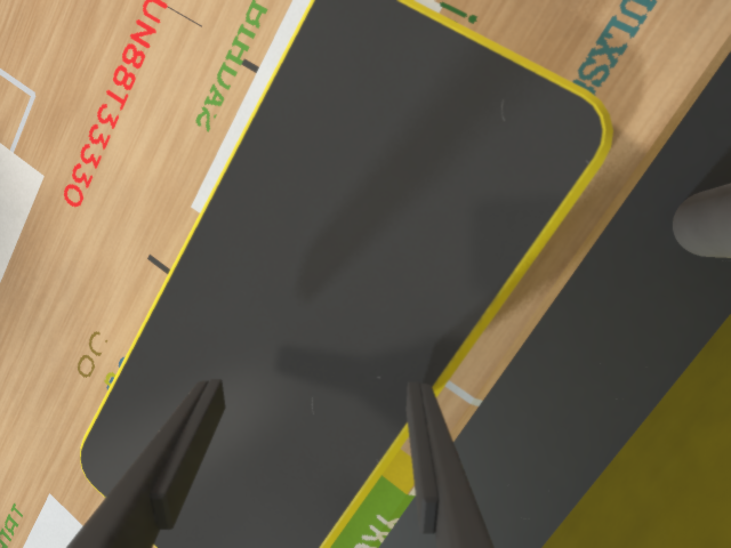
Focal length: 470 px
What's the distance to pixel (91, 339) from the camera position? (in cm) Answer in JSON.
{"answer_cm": 13.3}
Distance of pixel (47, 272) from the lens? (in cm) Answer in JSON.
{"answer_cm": 13.7}
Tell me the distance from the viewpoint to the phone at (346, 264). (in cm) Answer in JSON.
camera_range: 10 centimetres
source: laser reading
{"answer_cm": 10}
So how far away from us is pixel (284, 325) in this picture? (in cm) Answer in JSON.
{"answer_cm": 10.5}
